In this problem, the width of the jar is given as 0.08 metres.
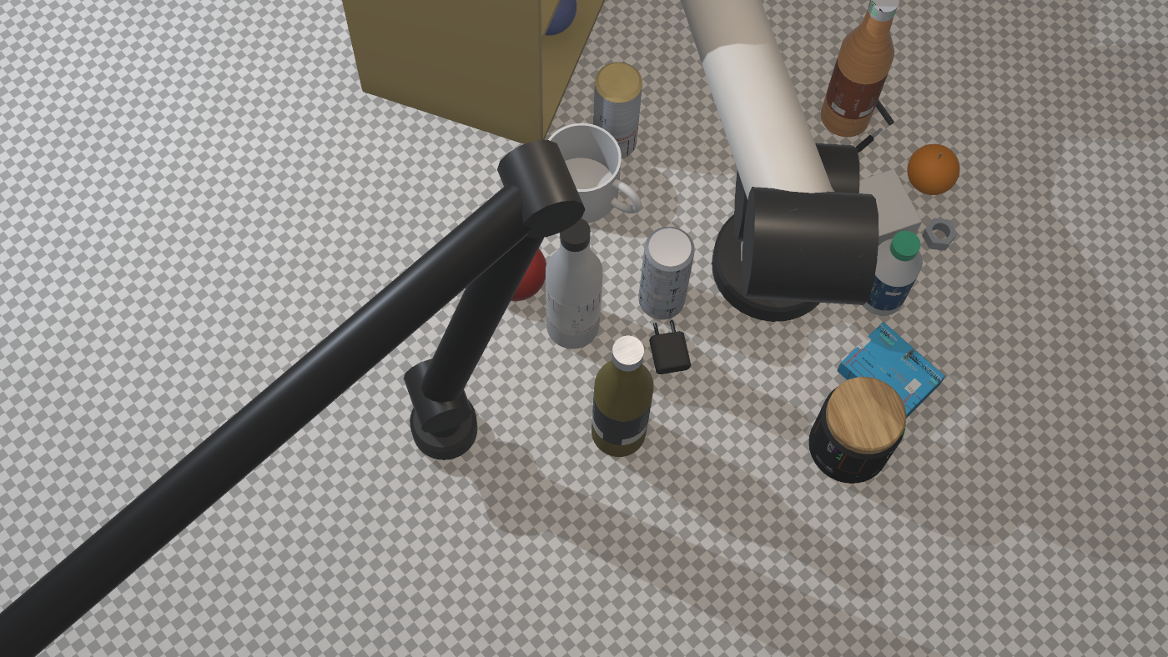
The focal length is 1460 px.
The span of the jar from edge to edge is 0.08 metres.
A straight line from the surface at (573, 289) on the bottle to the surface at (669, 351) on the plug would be 0.16 metres long.
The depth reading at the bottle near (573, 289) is 1.42 metres.
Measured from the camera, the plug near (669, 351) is 1.53 metres away.
